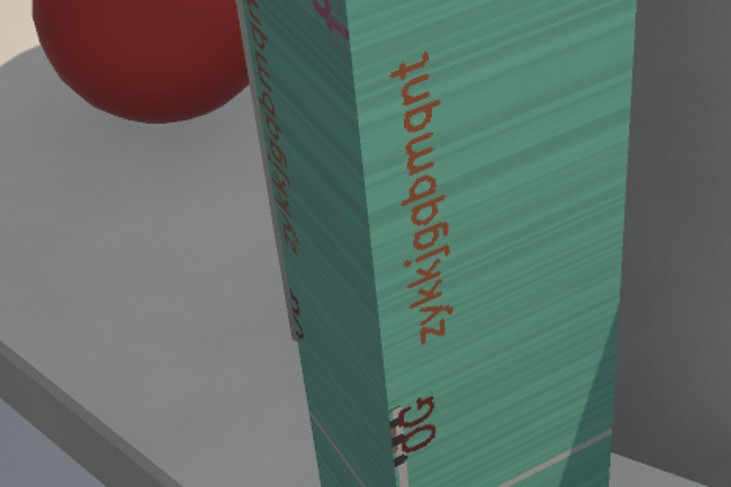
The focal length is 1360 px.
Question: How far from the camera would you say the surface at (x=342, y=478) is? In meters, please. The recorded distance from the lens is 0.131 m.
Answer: 0.131

